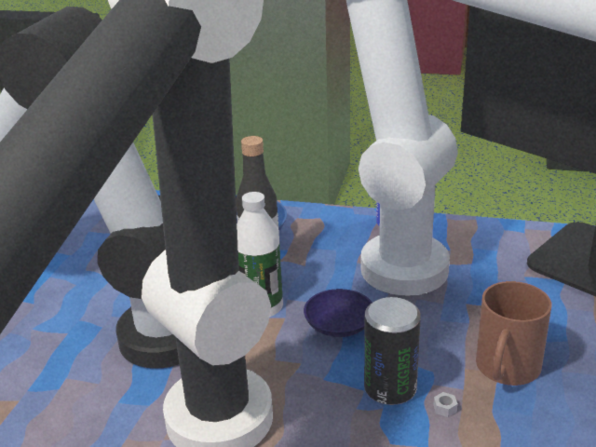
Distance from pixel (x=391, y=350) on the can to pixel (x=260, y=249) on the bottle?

9.7 inches

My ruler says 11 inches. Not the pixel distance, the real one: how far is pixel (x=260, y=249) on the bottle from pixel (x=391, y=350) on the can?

11 inches

